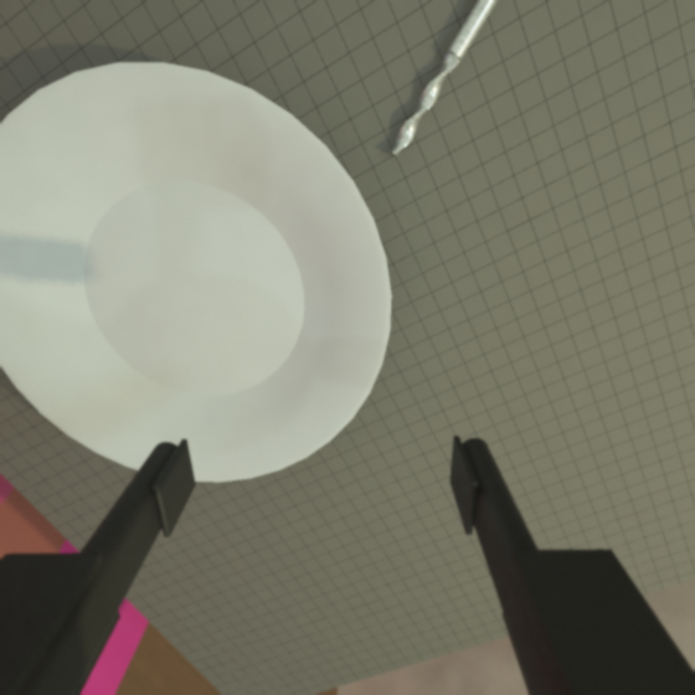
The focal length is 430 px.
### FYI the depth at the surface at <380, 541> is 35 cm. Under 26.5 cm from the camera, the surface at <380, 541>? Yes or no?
no

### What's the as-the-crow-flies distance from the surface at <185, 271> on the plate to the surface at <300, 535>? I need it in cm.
22.6

